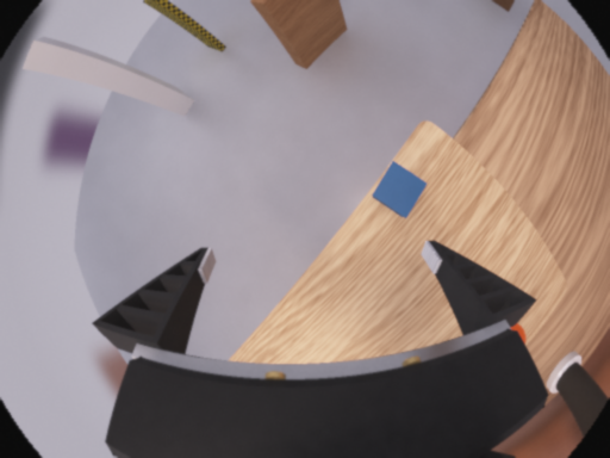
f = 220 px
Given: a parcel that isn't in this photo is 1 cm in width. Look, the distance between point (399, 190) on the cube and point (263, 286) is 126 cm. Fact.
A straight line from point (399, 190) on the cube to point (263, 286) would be 126 cm long.
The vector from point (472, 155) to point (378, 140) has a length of 95 cm.
